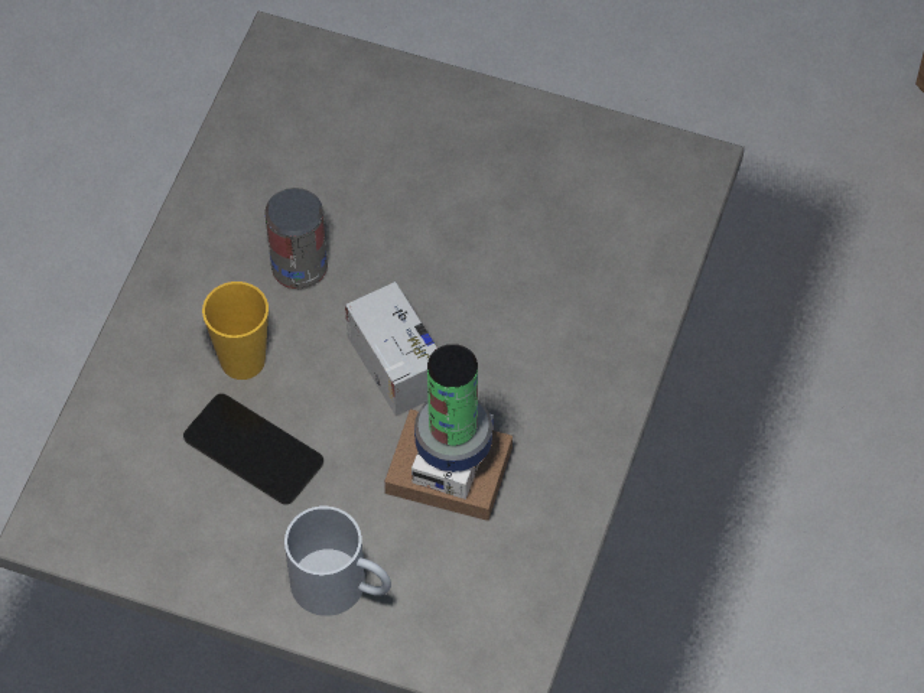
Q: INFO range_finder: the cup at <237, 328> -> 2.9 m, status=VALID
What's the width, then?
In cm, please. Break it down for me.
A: Depth = 290.0 cm (as stated)
Opposite edges: (208, 330), (266, 330)
Size in the image = 266 - 208 = 58 px
Focal length: about 2610 px
True size = depth * size in the image / focal length = 290.0 * 58 / 2610 = 6.4 cm
